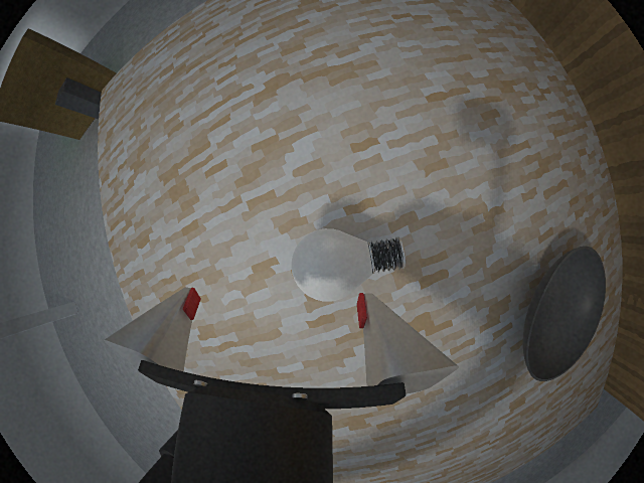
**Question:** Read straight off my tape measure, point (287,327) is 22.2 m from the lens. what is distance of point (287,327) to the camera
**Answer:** About 22.2 cm, going by the photo. Is 22.2 m a typo?

